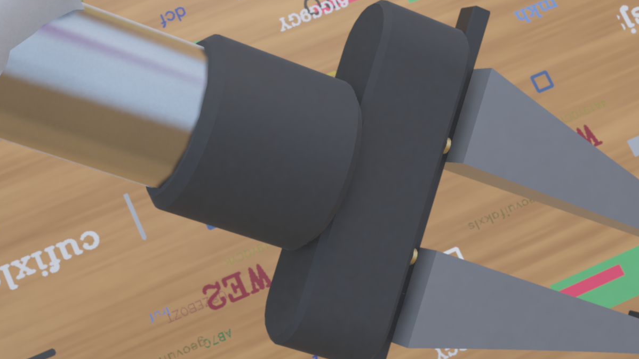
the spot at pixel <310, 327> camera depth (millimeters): 386
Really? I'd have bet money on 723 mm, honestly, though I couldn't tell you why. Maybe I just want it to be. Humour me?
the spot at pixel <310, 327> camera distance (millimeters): 386
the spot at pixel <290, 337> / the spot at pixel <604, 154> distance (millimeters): 114
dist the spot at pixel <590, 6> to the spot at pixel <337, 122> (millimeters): 431
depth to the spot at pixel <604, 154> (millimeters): 421
